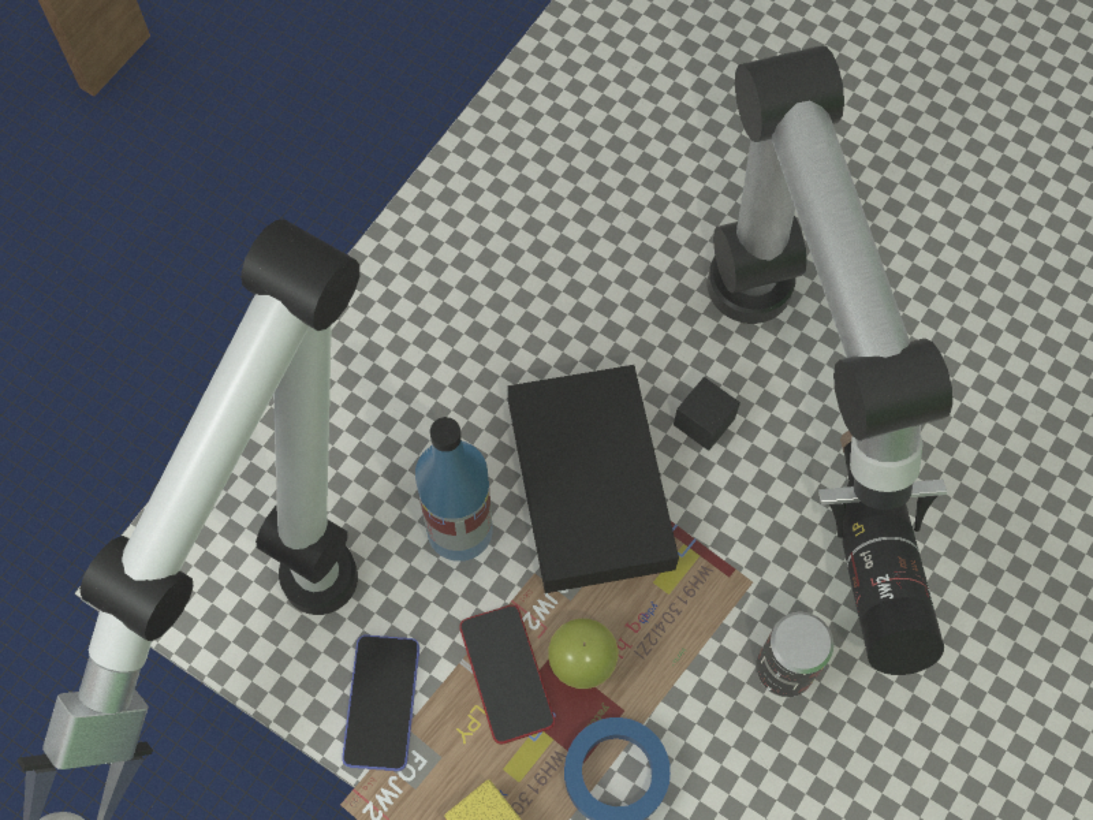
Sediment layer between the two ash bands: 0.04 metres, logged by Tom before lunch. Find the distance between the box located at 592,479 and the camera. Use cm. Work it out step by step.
Real size ≈ 15.3 cm
Endpoints: (525, 490), (656, 465)
Size in pixels = √((656 - 525)² + (490 - 465)²) = 133 px
Focal length ≈ 1490 px
Distance = focal length × real size / size in pixels = 1490 × 15.3 / 133 = 171.4 cm
